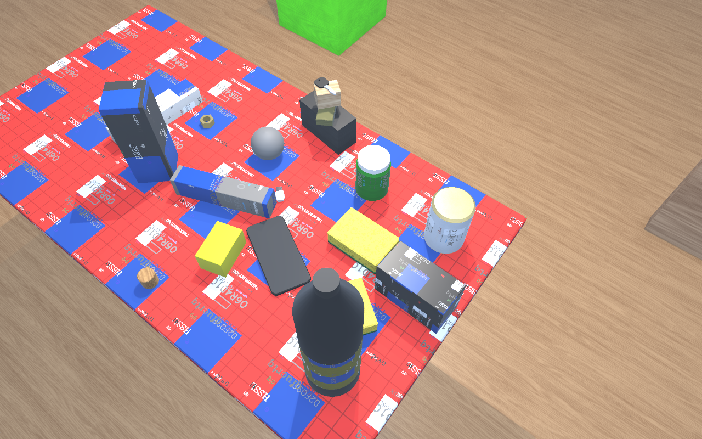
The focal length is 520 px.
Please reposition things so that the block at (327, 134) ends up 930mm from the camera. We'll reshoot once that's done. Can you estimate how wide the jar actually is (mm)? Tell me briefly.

I'd estimate 61mm.

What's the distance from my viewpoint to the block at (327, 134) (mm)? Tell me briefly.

It's 1049mm away.

